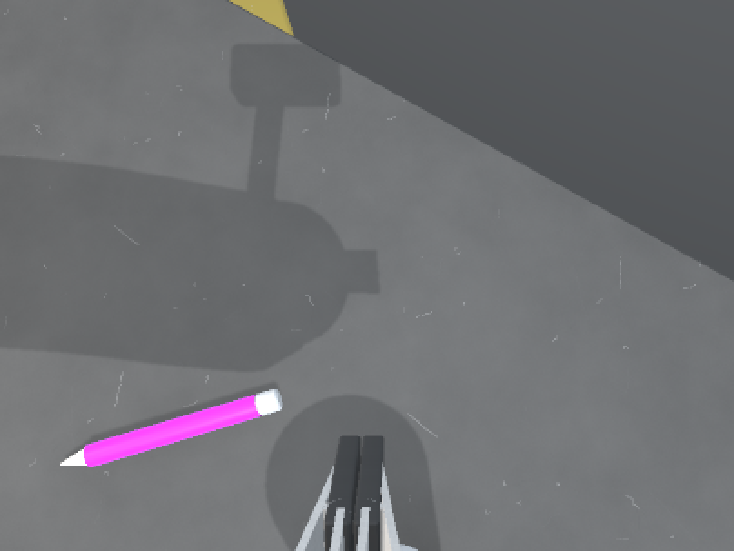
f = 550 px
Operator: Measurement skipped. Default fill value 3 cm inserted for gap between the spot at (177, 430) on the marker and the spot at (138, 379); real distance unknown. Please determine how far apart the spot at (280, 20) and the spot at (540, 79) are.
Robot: About 79.2 cm apart.
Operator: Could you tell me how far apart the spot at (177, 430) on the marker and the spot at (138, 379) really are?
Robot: Somewhere around 4.1 cm.
